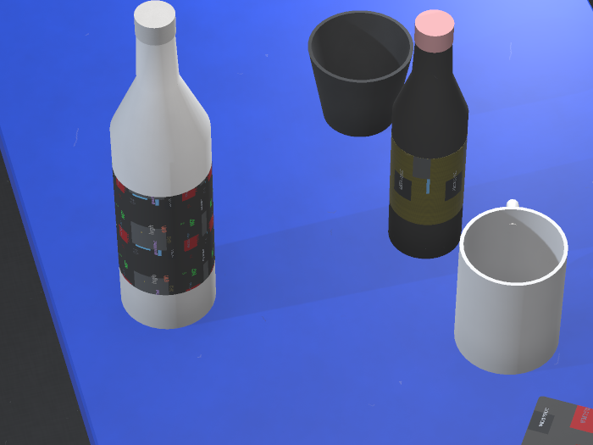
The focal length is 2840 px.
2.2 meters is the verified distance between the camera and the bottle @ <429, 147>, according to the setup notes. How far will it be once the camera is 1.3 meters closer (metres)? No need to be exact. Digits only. 0.9
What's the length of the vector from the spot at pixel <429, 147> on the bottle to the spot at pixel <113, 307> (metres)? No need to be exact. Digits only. 0.3
